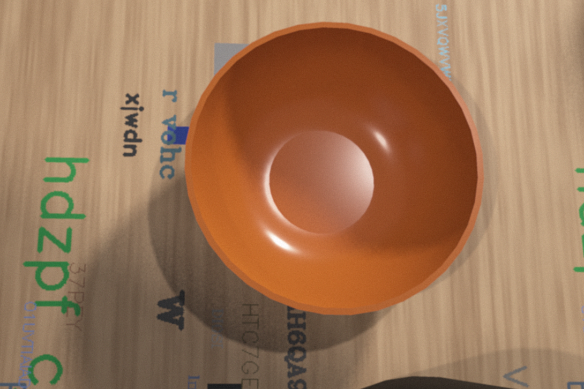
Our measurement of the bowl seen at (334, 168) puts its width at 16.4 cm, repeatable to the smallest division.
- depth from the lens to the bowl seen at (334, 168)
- 39.9 cm
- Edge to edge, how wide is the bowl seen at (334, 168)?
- 16.4 cm
